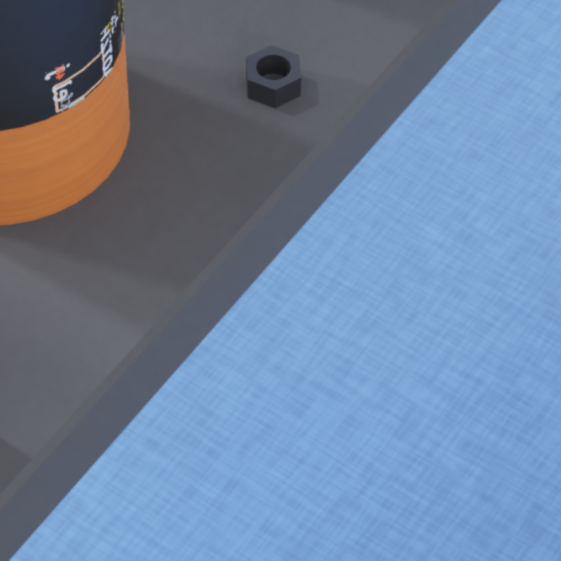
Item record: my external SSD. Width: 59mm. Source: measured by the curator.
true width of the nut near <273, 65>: 16mm.
